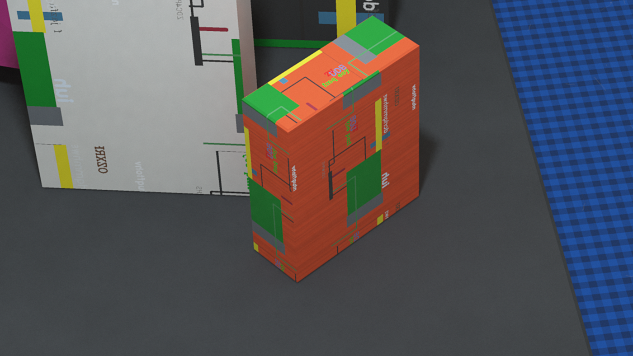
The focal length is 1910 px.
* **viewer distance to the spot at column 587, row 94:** 1974 millimeters
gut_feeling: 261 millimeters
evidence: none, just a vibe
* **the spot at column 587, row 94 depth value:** 1974 millimeters
